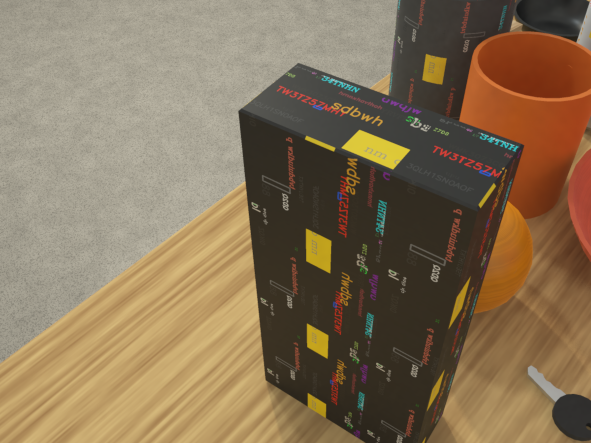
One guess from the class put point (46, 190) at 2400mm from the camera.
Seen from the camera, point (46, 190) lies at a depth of 1761mm.
